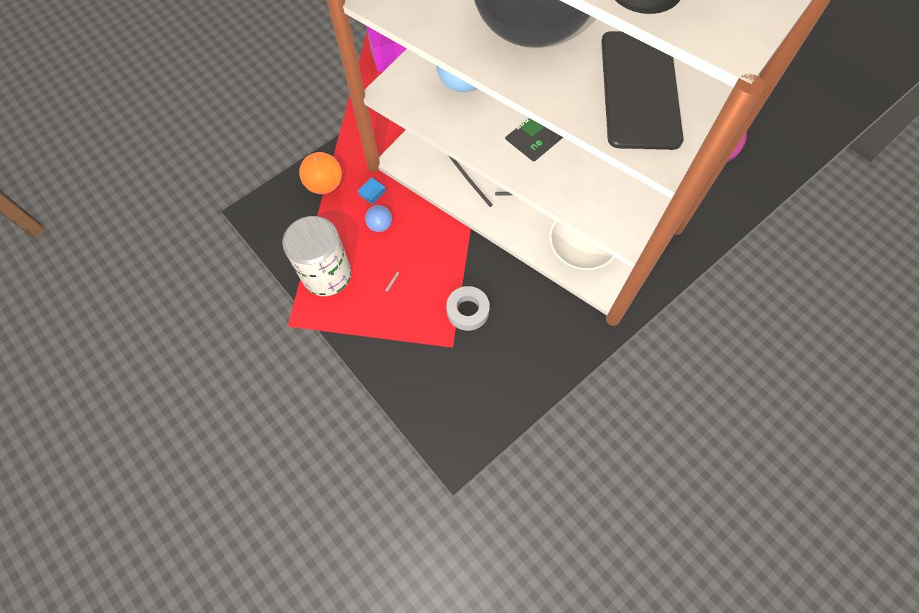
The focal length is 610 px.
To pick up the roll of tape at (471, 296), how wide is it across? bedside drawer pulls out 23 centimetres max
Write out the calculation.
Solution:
Distance ≈ 86.2 cm
Endpoints: (446, 308), (489, 308)
Apparent span = 489 - 446 = 43 px
Actual span = distance × apparent span / focal length = 86.2 × 43 / 610 = 6.1 cm
